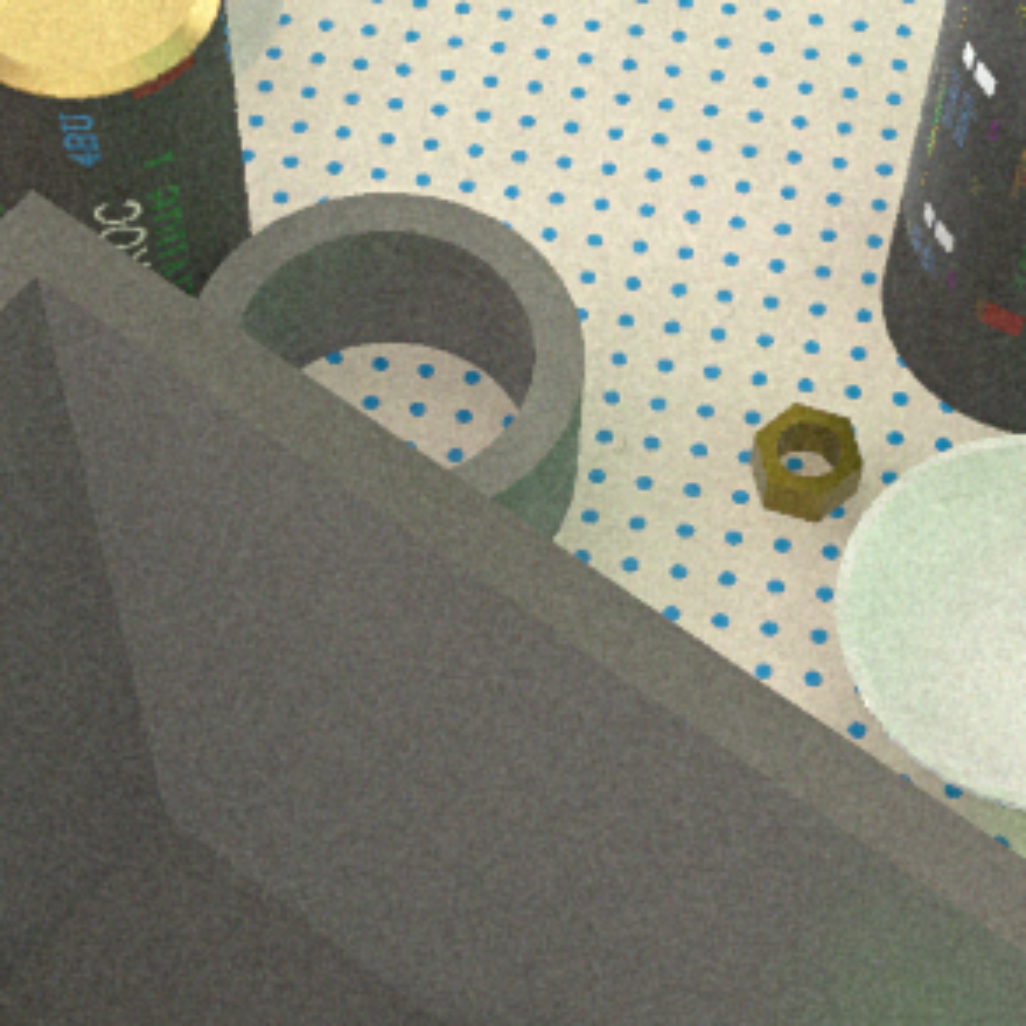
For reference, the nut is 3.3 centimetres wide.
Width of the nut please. 3.3 centimetres
